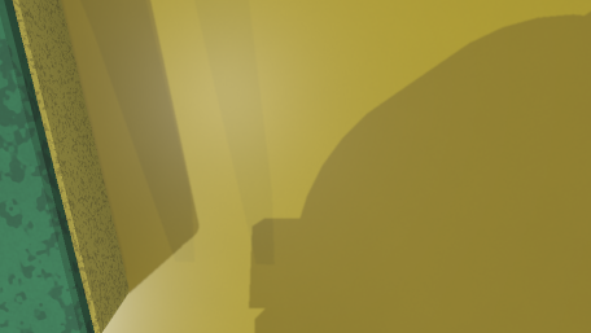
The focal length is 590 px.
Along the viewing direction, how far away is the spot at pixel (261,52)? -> Approximately 146 mm
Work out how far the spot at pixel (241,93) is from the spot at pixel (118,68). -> Approximately 31 mm
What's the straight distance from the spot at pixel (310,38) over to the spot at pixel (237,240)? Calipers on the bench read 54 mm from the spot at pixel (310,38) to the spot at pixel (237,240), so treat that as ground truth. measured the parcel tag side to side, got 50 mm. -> 54 mm
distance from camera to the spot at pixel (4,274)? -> Approximately 112 mm
